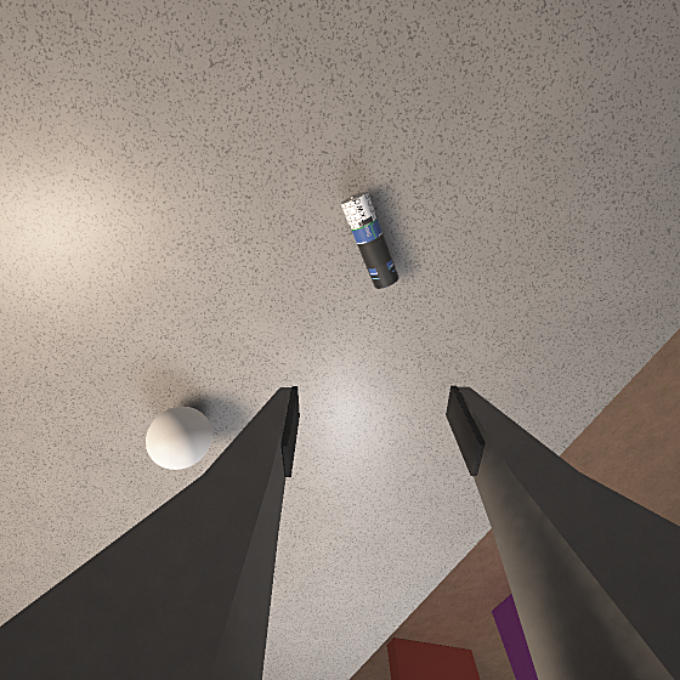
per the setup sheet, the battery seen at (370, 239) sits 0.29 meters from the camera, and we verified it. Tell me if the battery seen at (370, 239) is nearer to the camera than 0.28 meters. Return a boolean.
False
